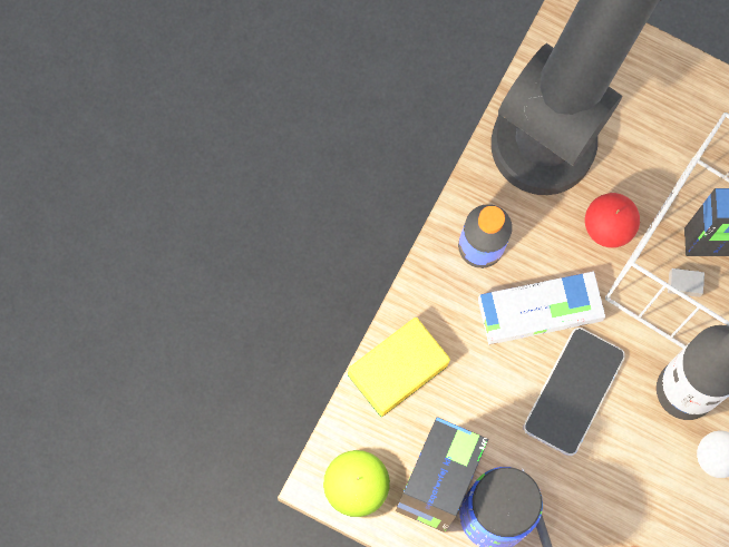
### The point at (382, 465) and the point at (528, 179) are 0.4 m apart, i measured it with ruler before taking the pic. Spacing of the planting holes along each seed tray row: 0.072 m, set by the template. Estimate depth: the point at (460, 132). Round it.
3 m.

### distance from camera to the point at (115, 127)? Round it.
3 m.

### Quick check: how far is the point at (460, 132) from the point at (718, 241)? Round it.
0.9 m.

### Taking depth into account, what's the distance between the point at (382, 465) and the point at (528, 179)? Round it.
0.4 m.

